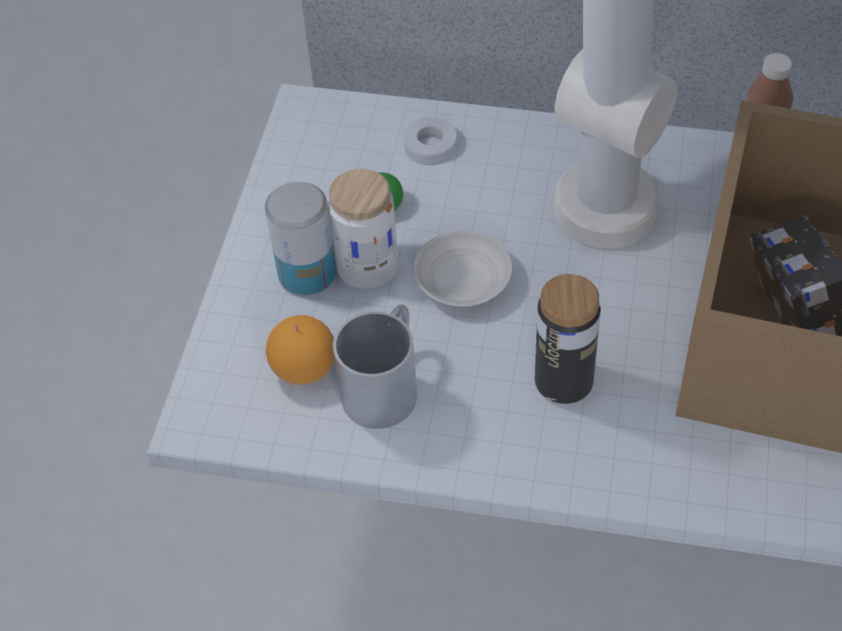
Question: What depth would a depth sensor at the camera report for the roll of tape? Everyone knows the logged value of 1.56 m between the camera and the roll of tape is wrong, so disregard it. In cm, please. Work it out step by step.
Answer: True size ~ 6.2 cm
Endpoints: (404, 141), (455, 141)
Size in the image = 455 - 404 = 51 px
Focal length ~ 1370 px
Depth = focal length * true size / size in the image = 1370 * 6.2 / 51 = 166.5 cm
